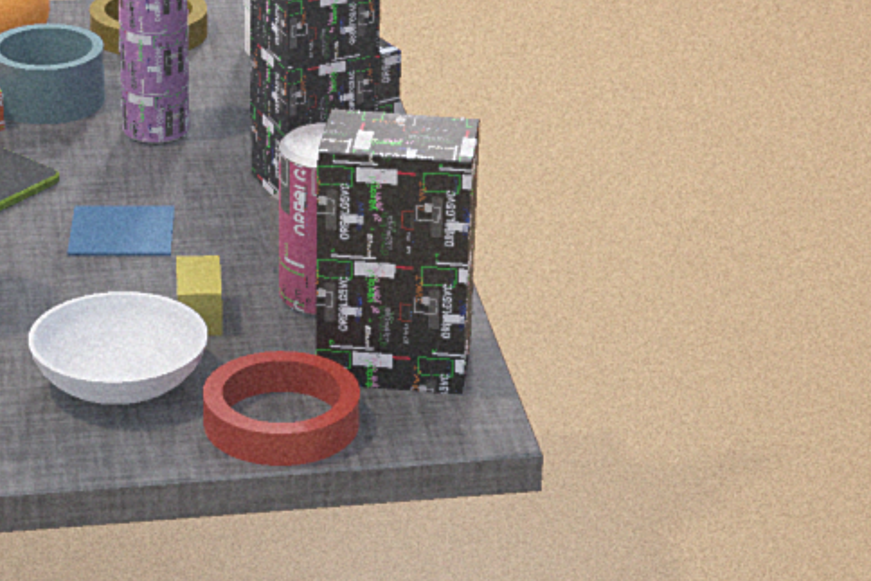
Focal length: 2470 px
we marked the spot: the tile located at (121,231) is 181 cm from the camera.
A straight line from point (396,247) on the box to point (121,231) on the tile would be 31 cm long.
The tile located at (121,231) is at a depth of 181 cm.
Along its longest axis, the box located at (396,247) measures 18 cm.
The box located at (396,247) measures 10 cm across.
